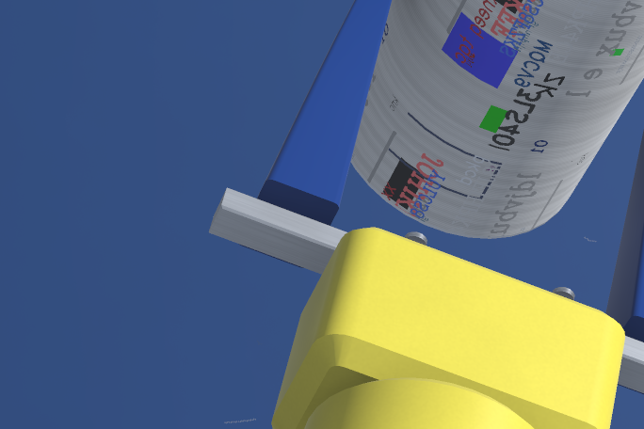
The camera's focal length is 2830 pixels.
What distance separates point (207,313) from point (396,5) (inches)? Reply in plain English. Between point (207,313) and point (396,5), the distance is 35.6 inches.
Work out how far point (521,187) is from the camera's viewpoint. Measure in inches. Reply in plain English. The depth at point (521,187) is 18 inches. Point (521,187) is at a depth of 18 inches.
